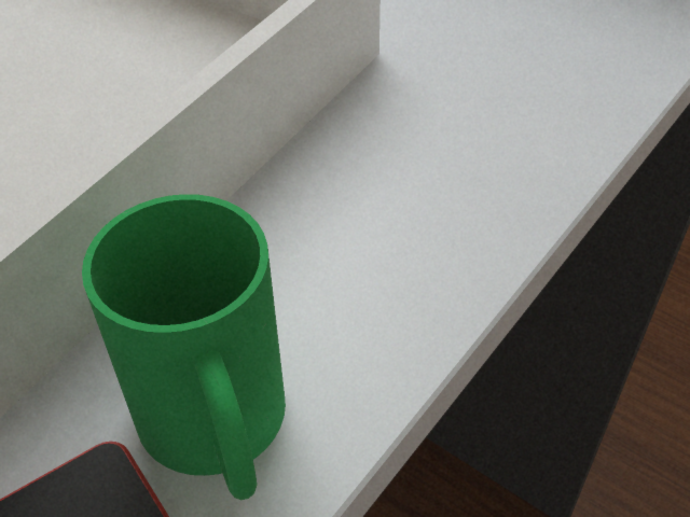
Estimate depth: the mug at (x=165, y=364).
~305 millimetres
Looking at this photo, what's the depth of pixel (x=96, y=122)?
~516 millimetres
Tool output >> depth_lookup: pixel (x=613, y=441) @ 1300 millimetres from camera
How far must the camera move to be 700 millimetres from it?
600 millimetres
